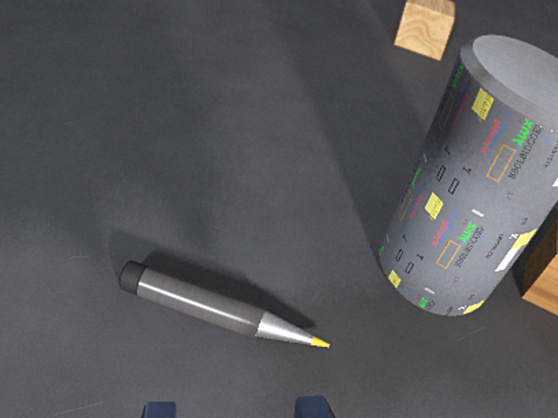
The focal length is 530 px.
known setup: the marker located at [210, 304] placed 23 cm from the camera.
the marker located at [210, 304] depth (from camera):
23 cm
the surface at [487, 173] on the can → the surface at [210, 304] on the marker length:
13.1 cm
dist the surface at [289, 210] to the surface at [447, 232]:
10.1 cm
